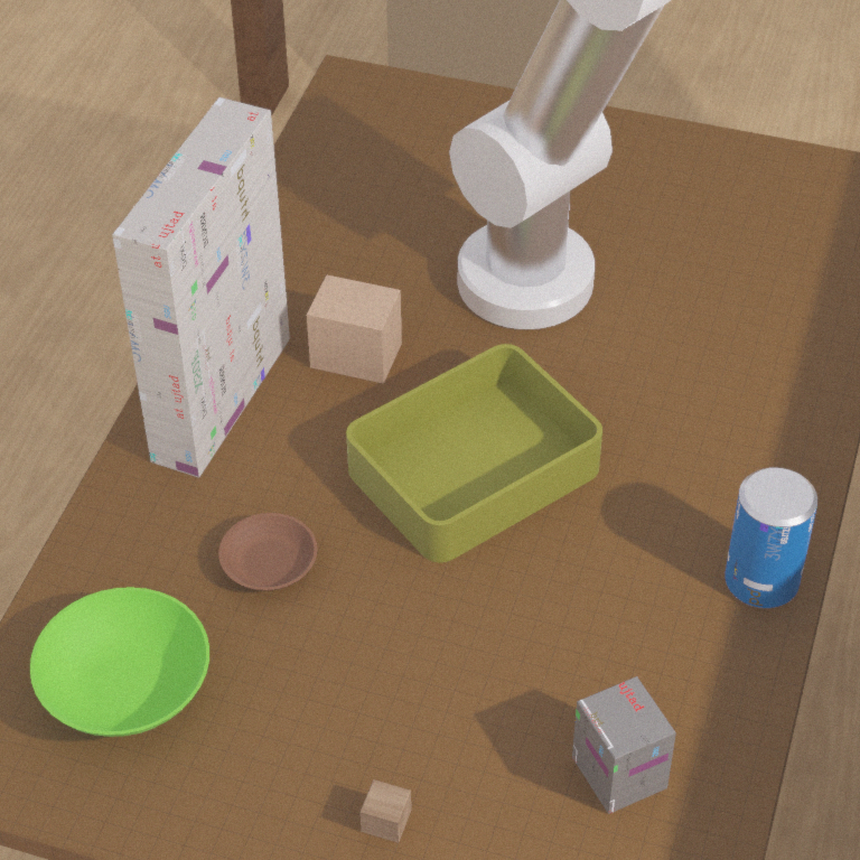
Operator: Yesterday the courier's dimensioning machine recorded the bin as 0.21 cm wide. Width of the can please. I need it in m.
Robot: 0.06 m.
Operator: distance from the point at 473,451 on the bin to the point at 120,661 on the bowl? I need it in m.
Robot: 0.4 m.
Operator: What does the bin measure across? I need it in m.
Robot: Roughly 0.21 m. The 0.21 cm figure must have the wrong number or unit.
